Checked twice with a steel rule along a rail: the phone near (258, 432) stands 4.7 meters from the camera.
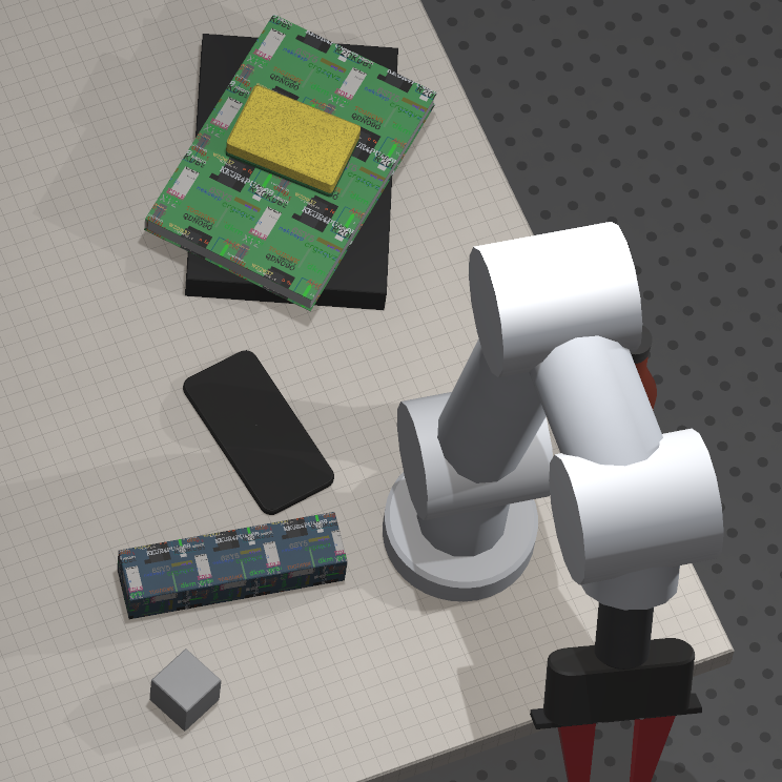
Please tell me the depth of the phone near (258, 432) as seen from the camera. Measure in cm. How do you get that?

Distance from the camera = 470.0 cm (given)
There's nothing to calculate: the depth is 470.0 cm.
